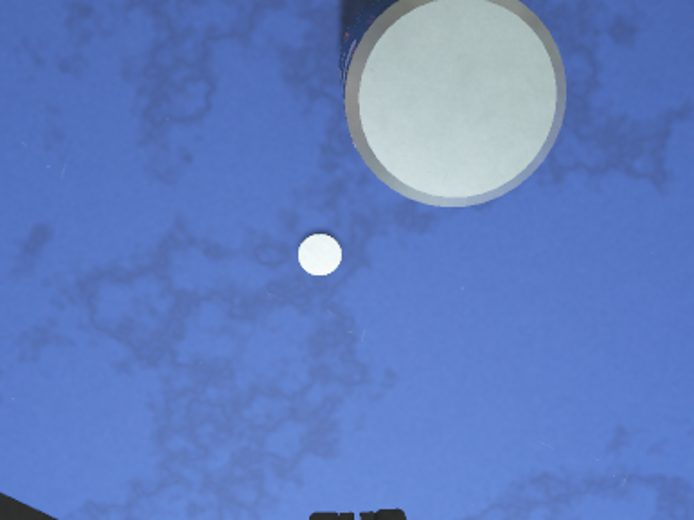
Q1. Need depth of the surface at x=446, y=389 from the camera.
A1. Approx. 418mm

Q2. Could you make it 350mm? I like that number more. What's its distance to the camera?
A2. Approx. 418mm

